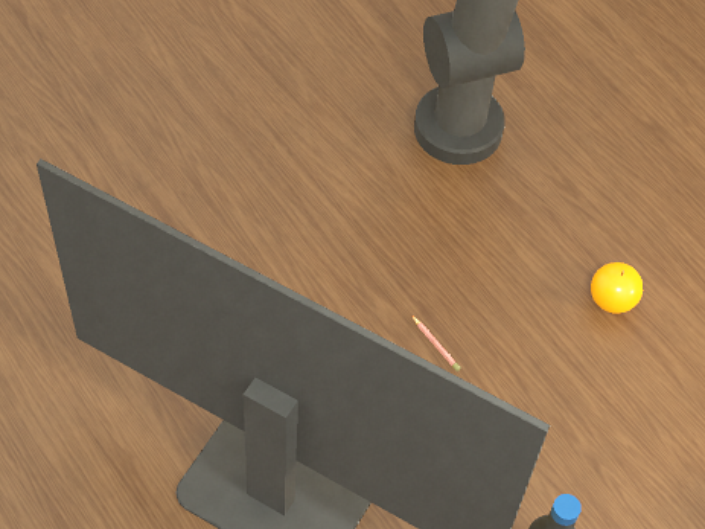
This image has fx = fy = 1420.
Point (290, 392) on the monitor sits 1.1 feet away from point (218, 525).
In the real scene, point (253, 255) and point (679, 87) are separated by 2.7 feet, point to point.
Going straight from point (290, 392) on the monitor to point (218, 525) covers 1.1 feet.
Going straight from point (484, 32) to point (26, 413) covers 2.9 feet.
